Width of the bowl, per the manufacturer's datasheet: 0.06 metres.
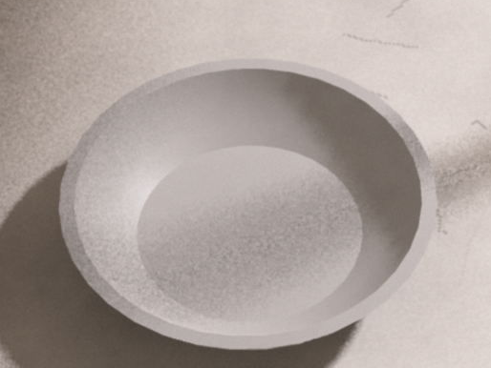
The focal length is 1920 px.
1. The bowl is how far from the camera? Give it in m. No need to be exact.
0.32 metres
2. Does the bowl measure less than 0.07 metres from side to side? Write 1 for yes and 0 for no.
1
